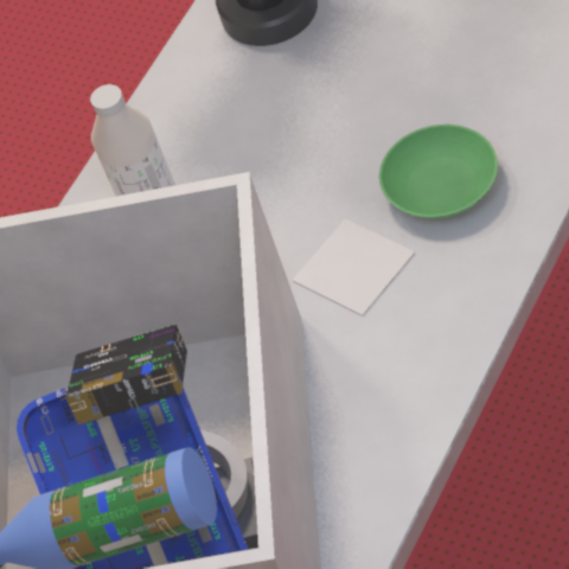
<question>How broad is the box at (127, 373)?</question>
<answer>0.11 metres</answer>
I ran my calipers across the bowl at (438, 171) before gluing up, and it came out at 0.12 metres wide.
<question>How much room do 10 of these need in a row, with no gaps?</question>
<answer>1.2 metres</answer>
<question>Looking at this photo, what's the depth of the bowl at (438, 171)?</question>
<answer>2.21 metres</answer>
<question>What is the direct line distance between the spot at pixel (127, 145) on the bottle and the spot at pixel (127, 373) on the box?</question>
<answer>0.36 metres</answer>
